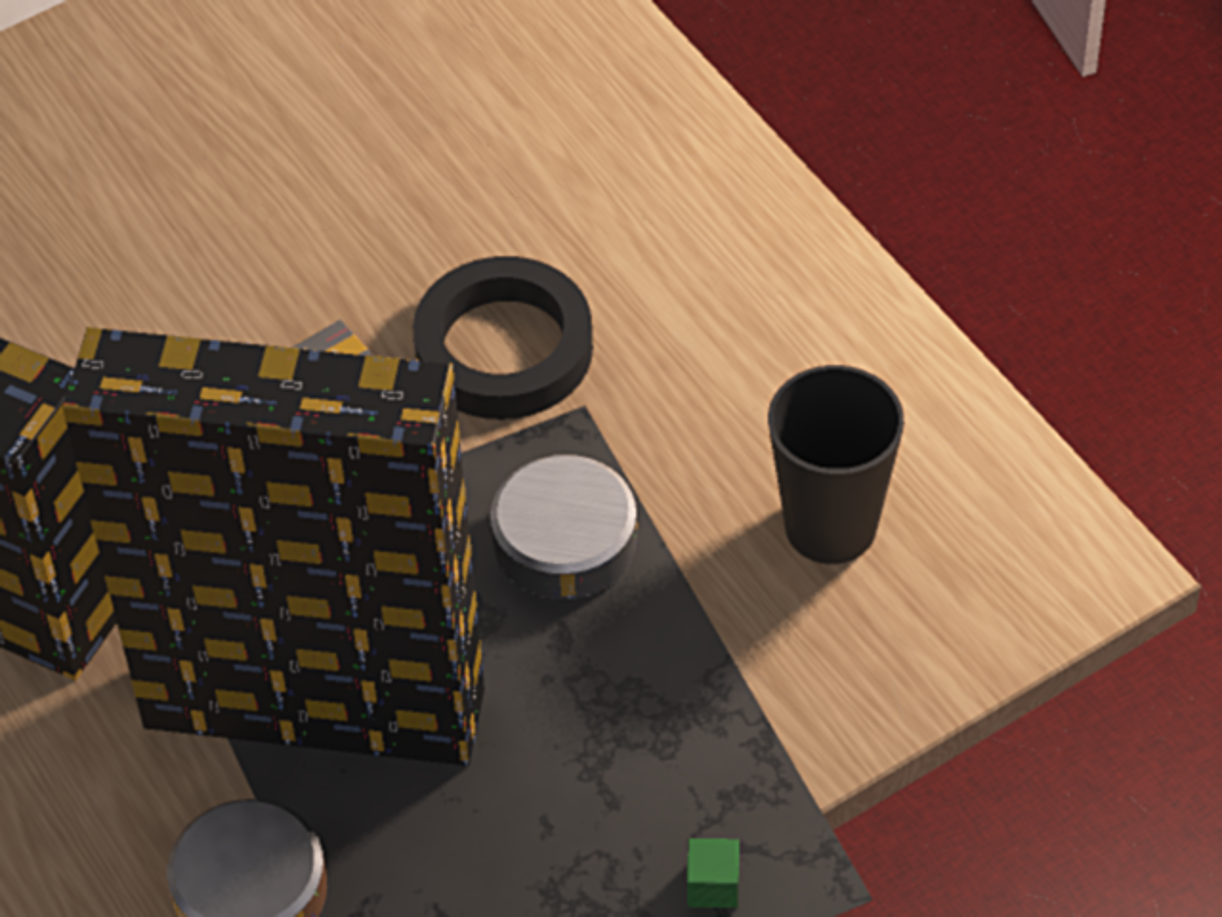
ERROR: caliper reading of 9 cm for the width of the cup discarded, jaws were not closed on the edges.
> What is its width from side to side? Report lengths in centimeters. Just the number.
7
